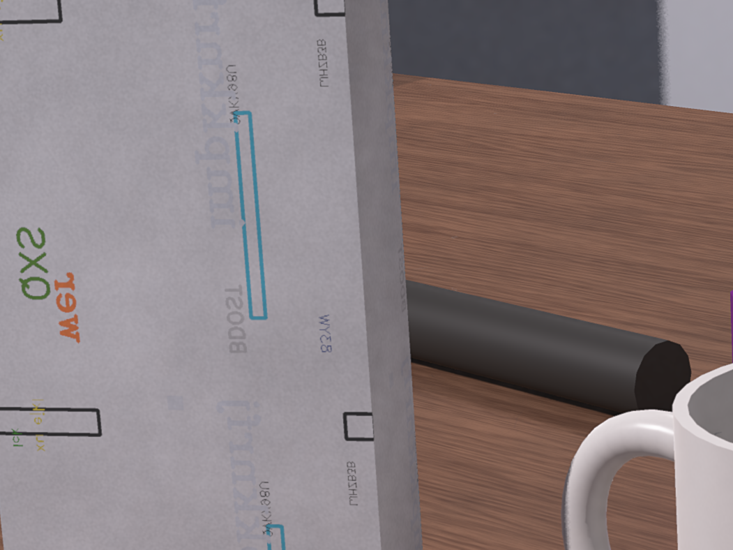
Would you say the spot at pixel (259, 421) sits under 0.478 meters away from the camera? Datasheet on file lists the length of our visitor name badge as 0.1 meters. No.
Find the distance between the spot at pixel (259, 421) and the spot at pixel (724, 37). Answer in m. 0.923
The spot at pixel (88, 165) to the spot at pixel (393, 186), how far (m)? 0.068
